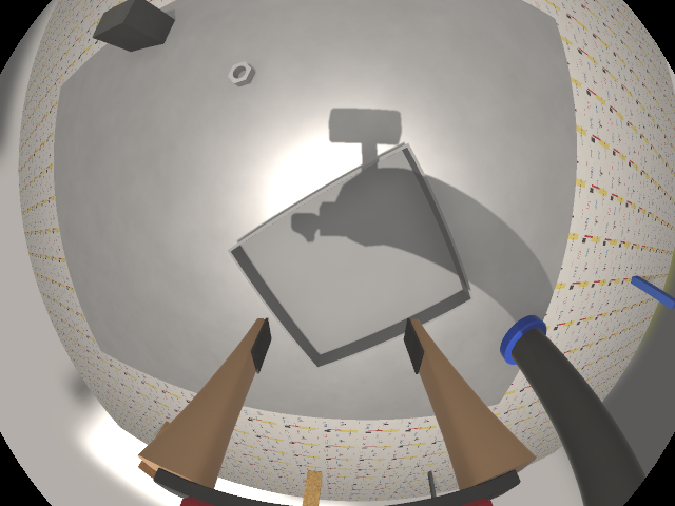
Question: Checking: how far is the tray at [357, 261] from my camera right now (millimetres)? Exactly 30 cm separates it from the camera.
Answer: 300

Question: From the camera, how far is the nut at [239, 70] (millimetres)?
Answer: 225

